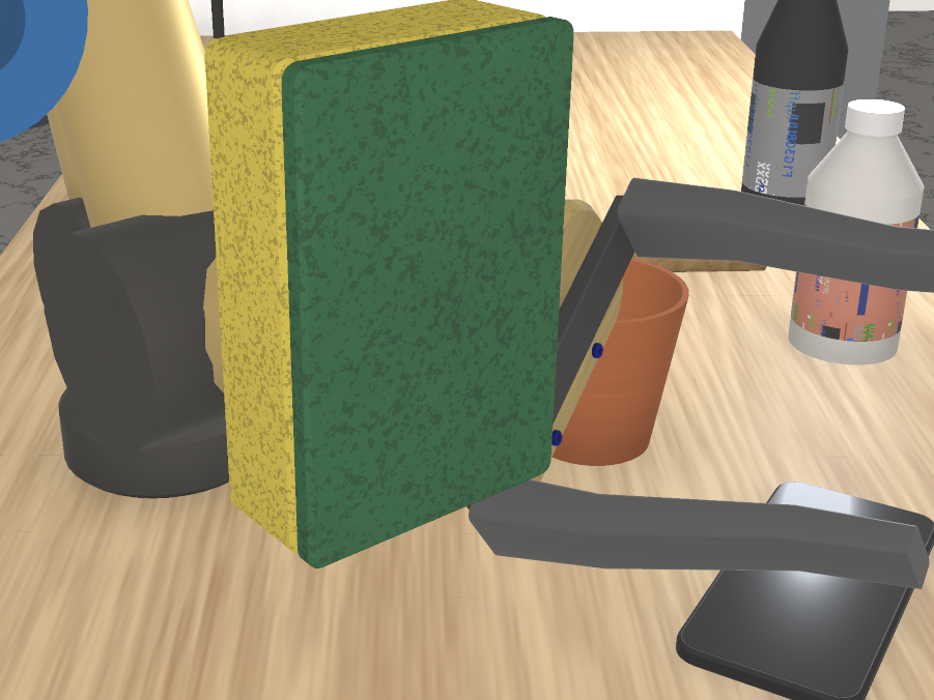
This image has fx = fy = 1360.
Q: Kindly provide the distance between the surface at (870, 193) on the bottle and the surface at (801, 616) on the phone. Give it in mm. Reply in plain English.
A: Going straight from the surface at (870, 193) on the bottle to the surface at (801, 616) on the phone covers 288 mm.
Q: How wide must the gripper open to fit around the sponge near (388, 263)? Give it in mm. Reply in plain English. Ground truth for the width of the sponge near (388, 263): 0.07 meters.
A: For the sponge near (388, 263), the width is 70 mm.
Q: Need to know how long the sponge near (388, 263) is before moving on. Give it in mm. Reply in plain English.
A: The longest visible dimension of the sponge near (388, 263) is 104 mm.
